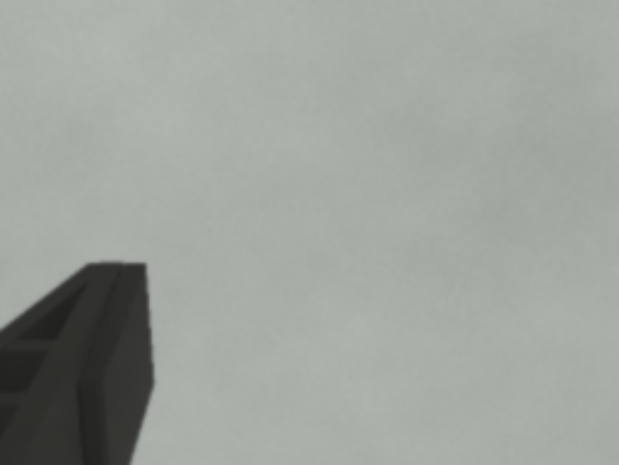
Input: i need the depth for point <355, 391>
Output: 31.2 cm
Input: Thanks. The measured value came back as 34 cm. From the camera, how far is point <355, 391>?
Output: 34 cm
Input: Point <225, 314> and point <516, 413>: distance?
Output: 5.9 cm
